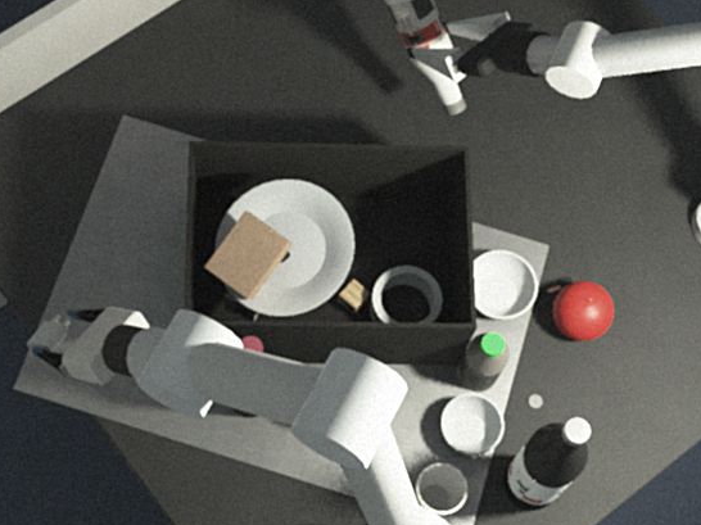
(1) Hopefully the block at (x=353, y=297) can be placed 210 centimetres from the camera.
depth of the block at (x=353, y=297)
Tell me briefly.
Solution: About 207 centimetres from the camera.
